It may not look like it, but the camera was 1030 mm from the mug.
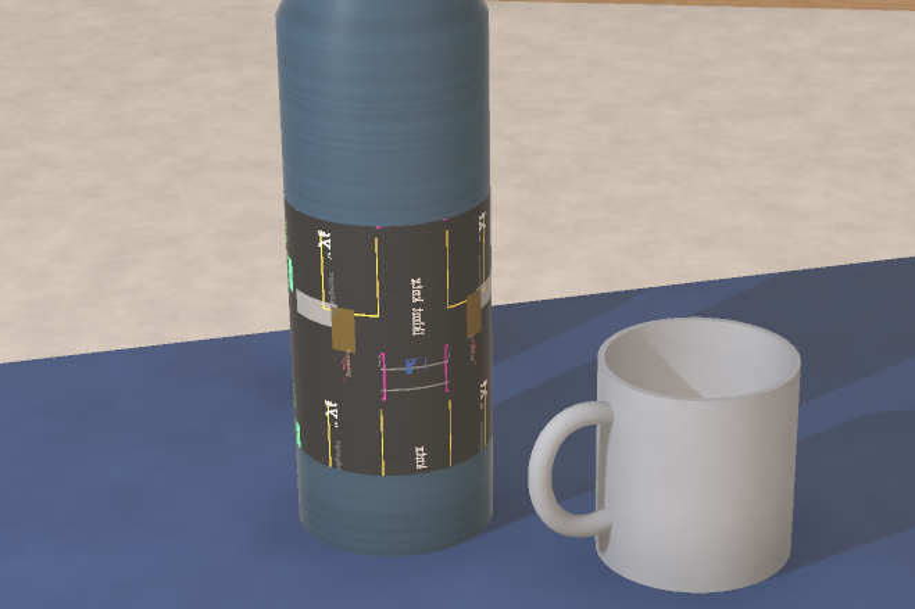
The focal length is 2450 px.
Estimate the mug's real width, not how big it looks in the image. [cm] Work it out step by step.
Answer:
Depth = 103.0 cm, as given
Edge pixels: (535, 446), (794, 460)
Apparent size = √((794 - 535)² + (460 - 446)²) = 259 px
Real size = depth · apparent size / focal length = 103.0 · 259 / 2450 = 10.9 cm
